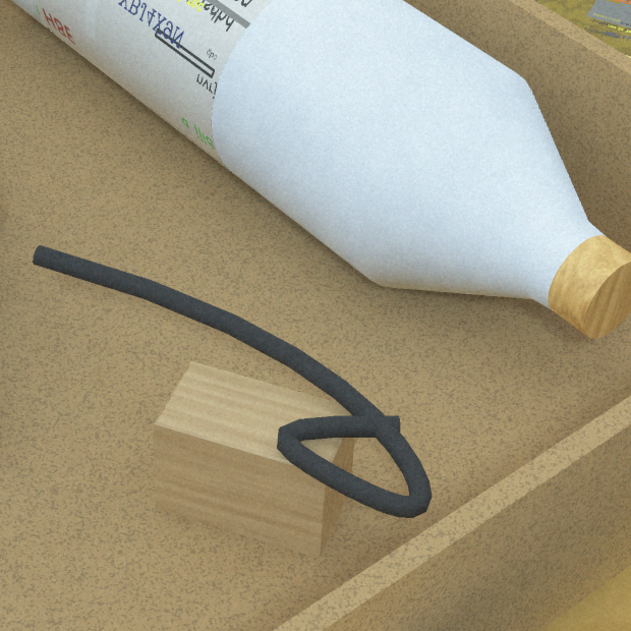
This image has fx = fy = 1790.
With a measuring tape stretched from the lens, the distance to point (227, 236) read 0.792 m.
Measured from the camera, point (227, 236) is 0.792 m away.
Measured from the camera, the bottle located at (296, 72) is 0.731 m away.
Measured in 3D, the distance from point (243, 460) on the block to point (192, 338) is 0.116 m.
